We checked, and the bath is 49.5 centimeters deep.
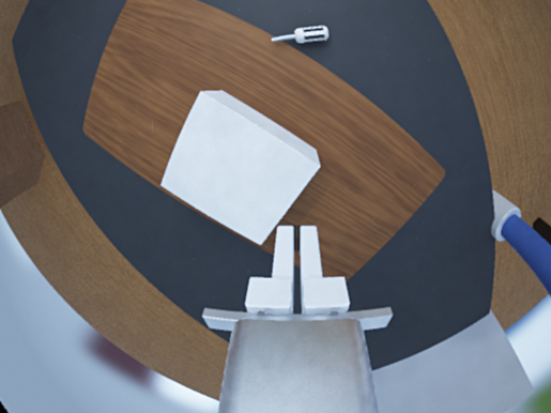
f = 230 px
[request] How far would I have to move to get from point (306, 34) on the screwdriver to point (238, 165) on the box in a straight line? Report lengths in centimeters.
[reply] approx 18 centimeters
